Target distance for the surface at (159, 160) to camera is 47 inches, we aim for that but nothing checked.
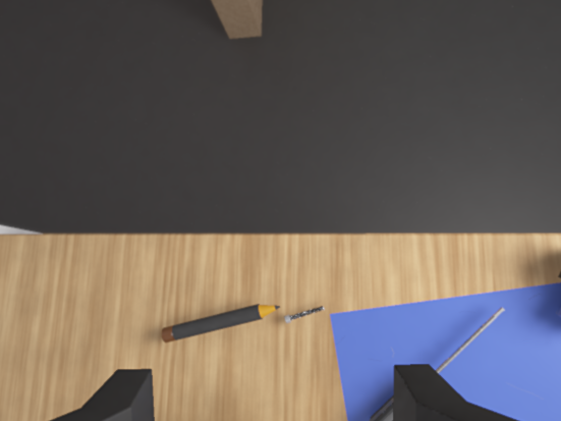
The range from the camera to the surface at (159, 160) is 57.3 inches.
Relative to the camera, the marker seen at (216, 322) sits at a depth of 16.2 inches.
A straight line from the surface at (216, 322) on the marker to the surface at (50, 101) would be 58.4 inches long.
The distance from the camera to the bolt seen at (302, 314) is 16.1 inches.
